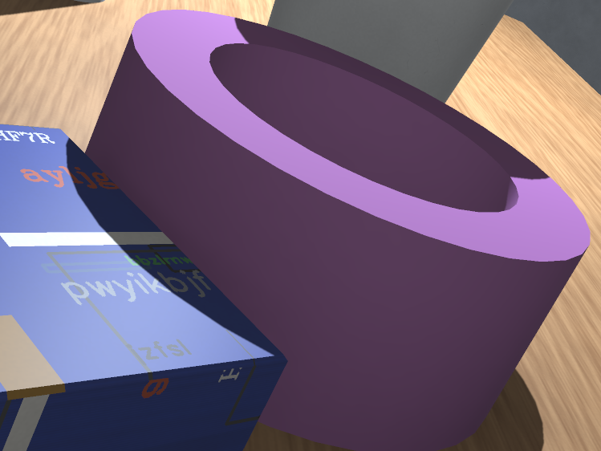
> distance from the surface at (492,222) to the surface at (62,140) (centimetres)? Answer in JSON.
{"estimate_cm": 8.7}
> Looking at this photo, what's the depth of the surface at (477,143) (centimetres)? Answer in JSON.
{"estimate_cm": 26.3}
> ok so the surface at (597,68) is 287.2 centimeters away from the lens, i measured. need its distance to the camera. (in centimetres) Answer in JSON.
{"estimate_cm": 287.2}
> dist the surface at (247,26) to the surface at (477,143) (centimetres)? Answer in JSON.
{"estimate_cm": 6.6}
